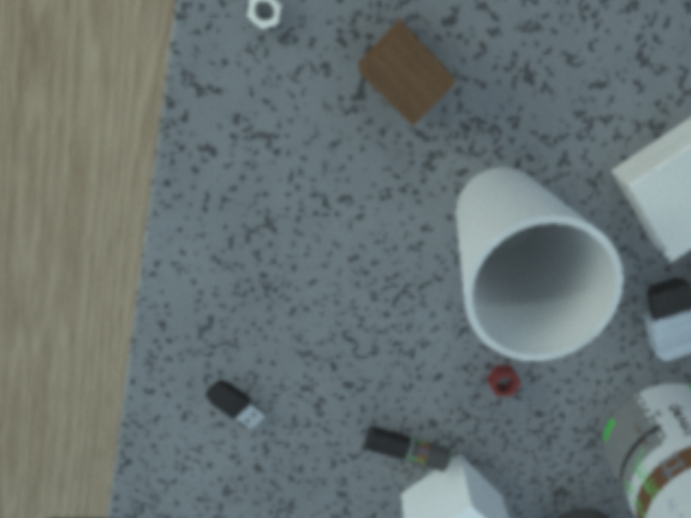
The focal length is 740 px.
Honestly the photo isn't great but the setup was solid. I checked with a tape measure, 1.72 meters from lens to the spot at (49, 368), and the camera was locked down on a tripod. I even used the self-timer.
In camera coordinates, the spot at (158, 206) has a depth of 0.44 meters.
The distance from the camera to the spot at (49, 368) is 1.72 meters.
